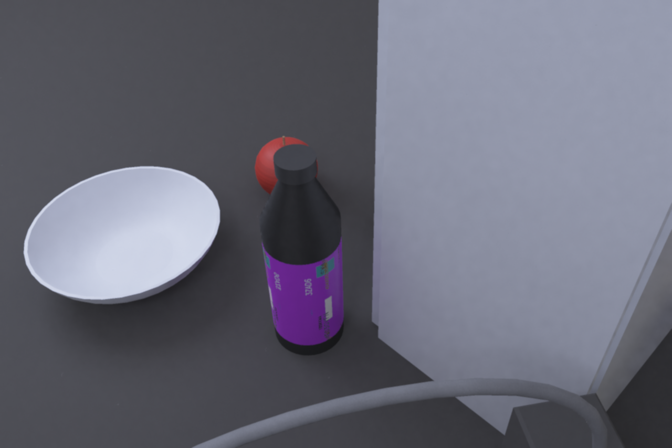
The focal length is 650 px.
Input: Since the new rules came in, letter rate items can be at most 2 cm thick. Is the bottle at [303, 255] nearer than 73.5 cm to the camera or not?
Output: yes
